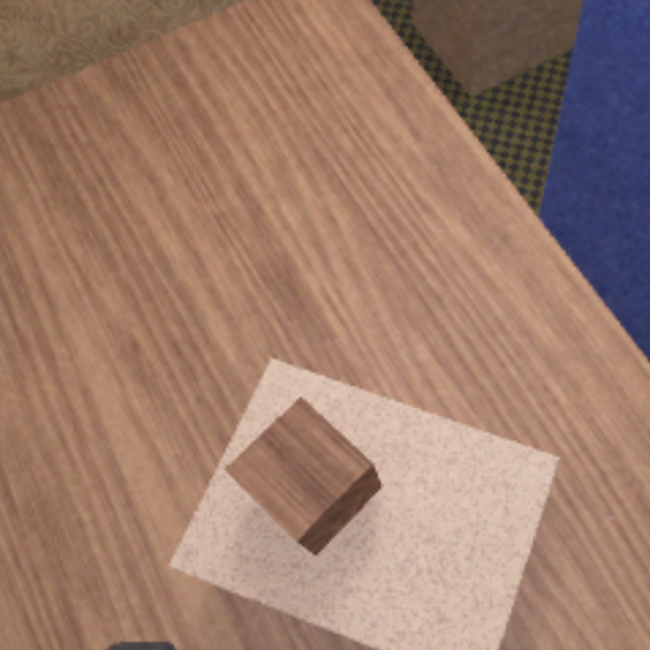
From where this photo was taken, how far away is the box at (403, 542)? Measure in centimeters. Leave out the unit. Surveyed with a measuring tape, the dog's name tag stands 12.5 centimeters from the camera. 33.2
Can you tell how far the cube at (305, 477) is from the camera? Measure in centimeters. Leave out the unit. 30.8
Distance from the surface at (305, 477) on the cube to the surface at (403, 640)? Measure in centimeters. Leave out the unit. 9.3
